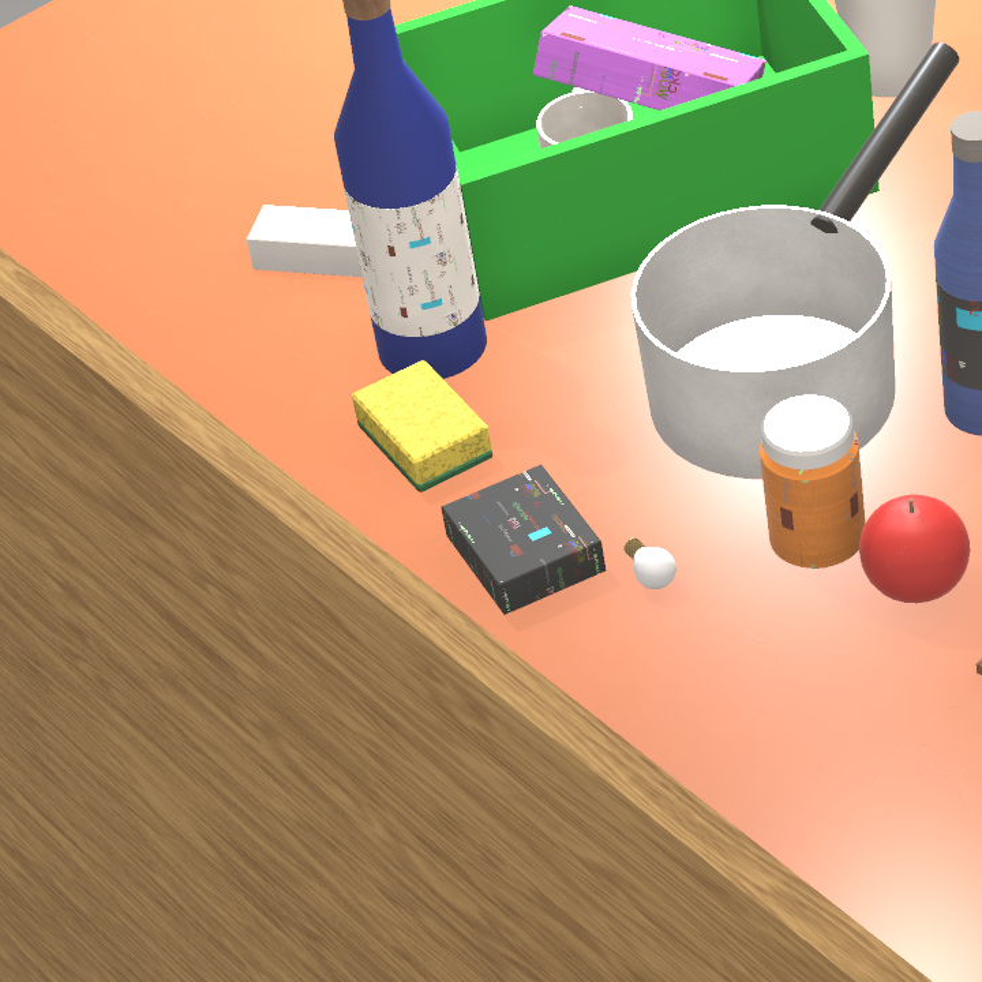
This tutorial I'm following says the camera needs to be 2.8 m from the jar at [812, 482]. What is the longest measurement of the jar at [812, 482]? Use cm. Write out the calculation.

Distance from the camera ≈ 220.9 cm
Endpoints: (804, 396), (820, 567)
Apparent size = √((820 − 804)² + (567 − 396)²) = 172 px
Focal length ≈ 3530 px
Real size = distance from the camera × apparent size / focal length = 220.9 × 172 / 3530 = 10.8 cm
